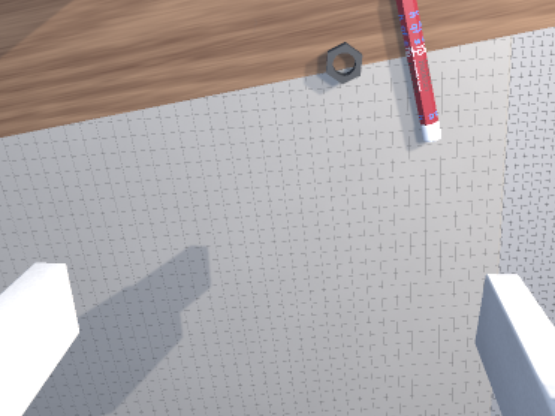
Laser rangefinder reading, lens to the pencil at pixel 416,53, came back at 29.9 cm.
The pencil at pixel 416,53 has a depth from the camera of 29.9 cm.
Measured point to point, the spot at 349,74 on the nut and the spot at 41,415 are 37.3 cm apart.
